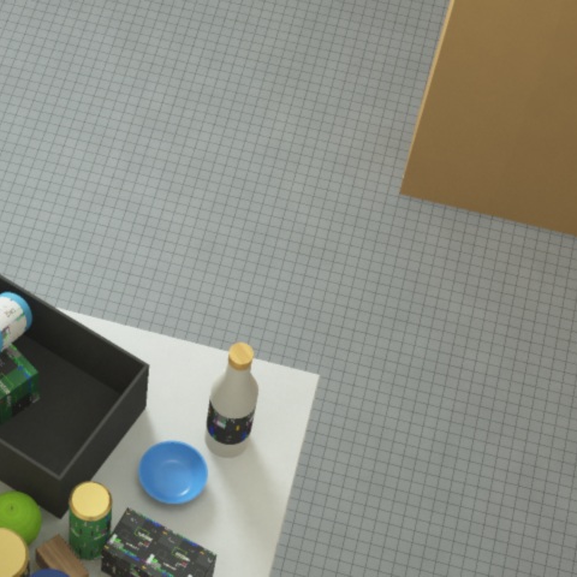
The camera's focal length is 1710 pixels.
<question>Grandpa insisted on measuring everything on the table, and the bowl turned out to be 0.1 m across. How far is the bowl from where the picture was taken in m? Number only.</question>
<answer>2.6</answer>
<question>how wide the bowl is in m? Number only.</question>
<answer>0.1</answer>
